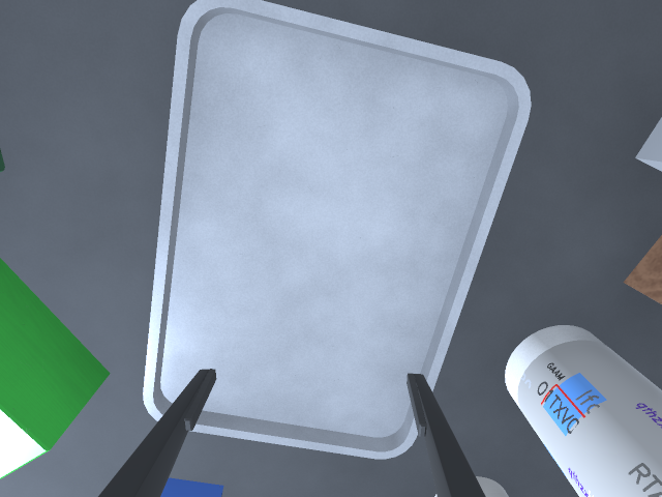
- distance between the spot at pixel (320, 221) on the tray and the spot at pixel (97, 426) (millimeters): 167
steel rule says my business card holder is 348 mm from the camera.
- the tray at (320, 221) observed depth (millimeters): 190
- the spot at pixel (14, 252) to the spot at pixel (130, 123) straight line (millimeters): 84
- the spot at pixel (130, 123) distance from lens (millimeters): 177
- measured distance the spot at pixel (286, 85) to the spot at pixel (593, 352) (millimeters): 181
